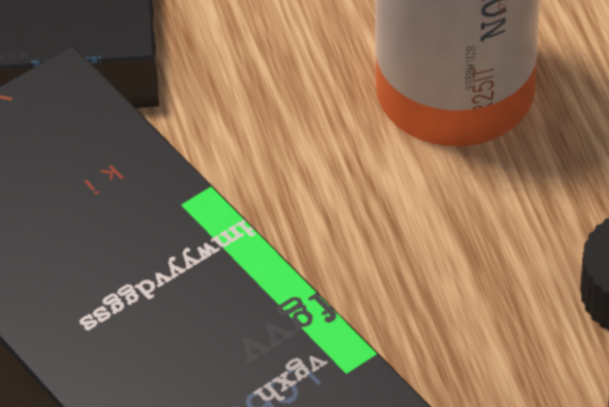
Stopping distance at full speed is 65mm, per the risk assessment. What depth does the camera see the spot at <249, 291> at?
about 747mm
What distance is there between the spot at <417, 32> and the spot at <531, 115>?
about 54mm
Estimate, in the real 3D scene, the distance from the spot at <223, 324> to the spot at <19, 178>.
about 67mm
